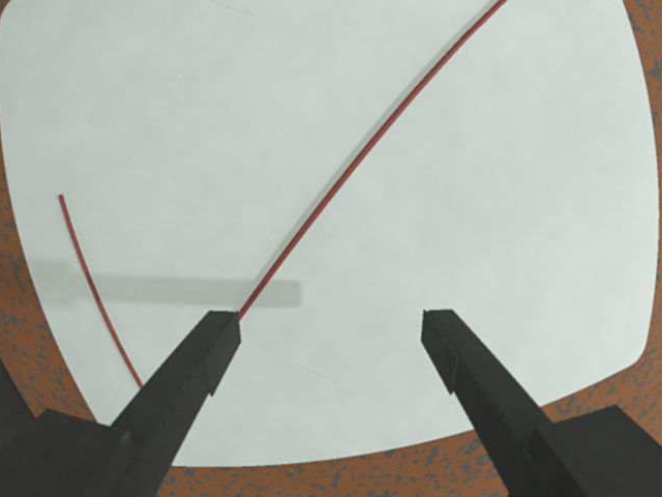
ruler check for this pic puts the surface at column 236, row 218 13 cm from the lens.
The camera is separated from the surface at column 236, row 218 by 13 cm.
